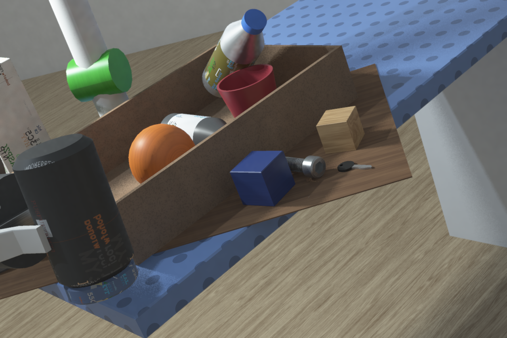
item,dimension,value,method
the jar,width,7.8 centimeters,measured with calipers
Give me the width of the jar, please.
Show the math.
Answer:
True span = 7.8 cm, as given
No estimate is needed, so the answer is 7.8 cm.
